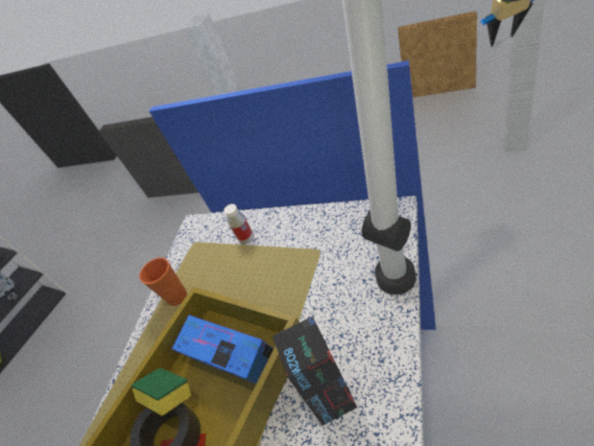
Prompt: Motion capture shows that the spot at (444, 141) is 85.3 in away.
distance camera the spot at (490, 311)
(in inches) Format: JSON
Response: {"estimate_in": 58.9}

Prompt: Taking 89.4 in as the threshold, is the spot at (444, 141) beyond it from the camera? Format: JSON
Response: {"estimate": false}

